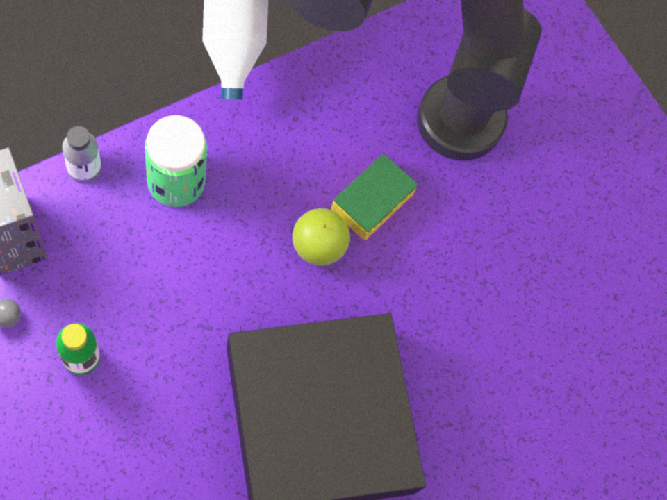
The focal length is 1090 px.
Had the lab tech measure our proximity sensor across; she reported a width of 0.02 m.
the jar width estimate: 0.08 m
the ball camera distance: 1.43 m
